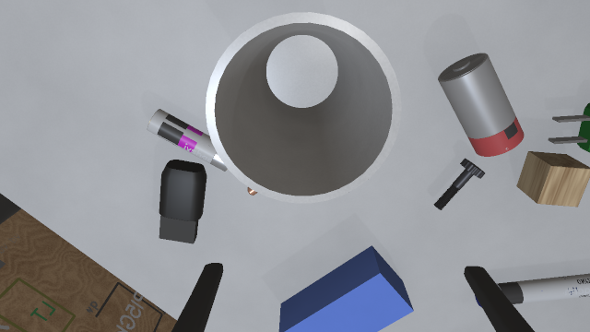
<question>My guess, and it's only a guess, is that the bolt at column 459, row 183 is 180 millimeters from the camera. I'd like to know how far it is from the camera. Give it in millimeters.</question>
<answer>230 millimeters.</answer>
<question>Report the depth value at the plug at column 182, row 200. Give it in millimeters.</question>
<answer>229 millimeters.</answer>
